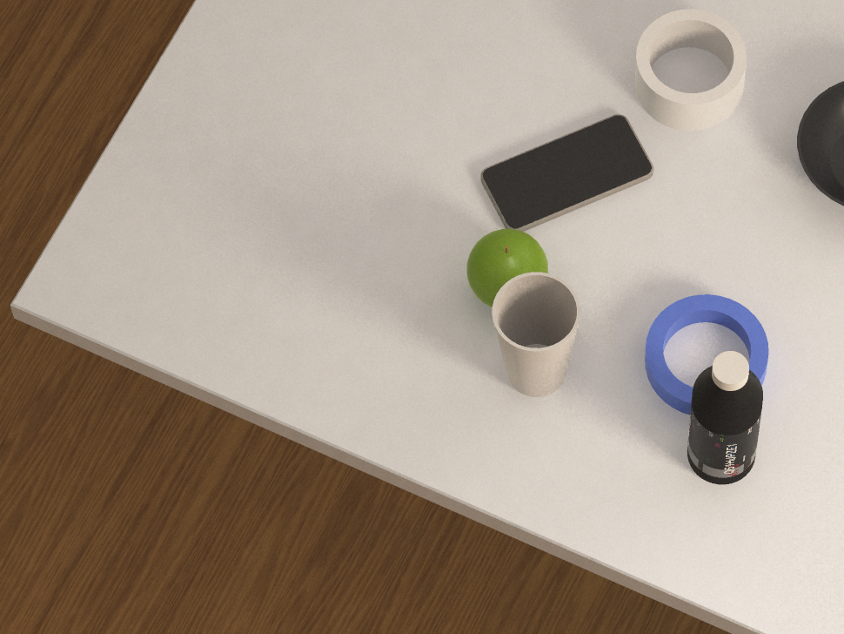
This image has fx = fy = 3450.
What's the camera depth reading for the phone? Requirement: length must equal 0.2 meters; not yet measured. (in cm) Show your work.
Real size ≈ 14.5 cm
Opposite edges: (493, 204), (640, 143)
Apparent size = √((640 − 493)² + (204 − 143)²) = 159 px
Distance = focal length × real size ÷ apparent size = 3450 × 14.5 ÷ 159 = 314.6 cm
